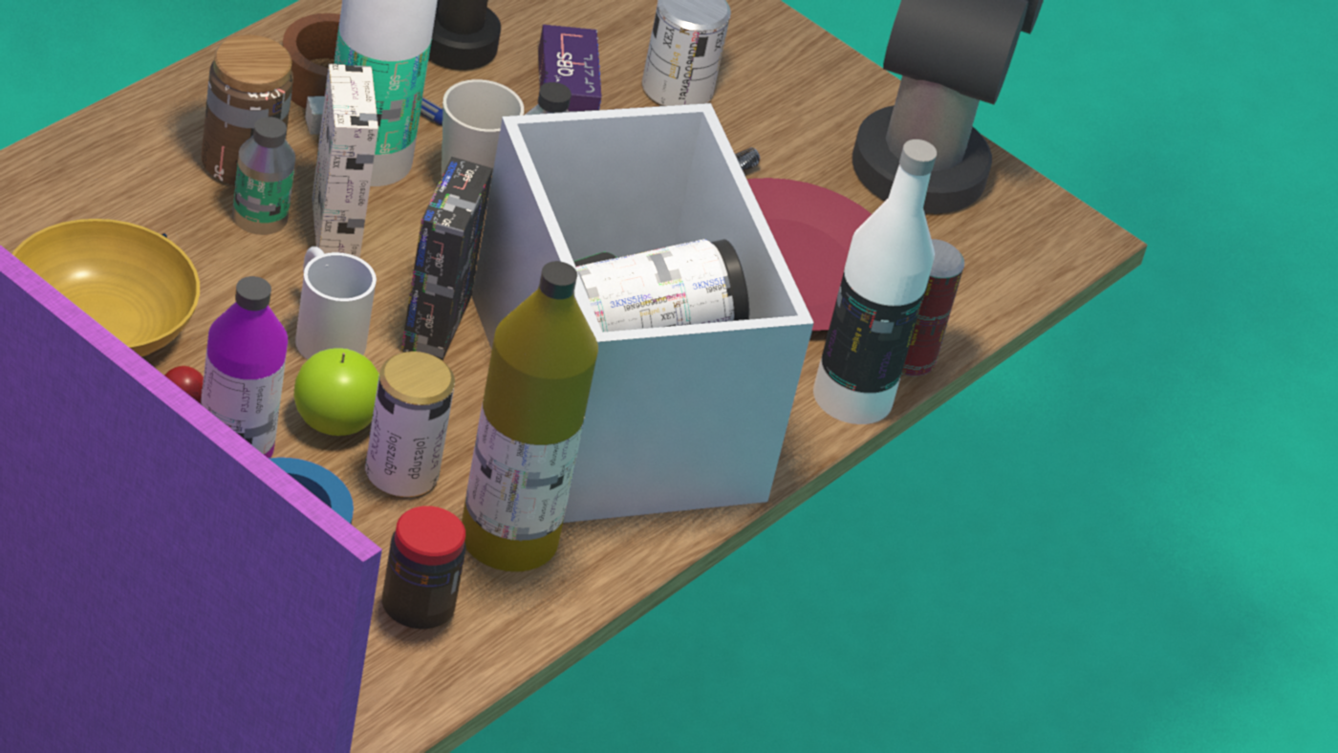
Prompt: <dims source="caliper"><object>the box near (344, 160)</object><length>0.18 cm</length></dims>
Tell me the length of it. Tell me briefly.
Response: About 0.18 m, going by the photo. Is 0.18 cm a typo?

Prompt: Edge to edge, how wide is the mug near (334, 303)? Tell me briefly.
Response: About 0.06 m.

